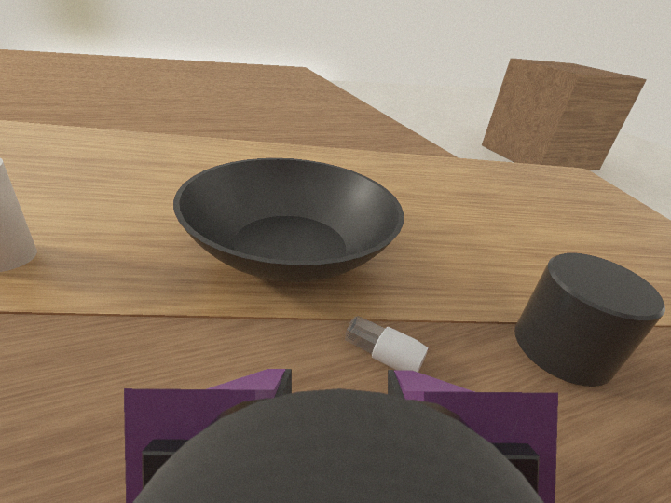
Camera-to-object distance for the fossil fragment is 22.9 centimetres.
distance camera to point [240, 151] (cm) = 36.4
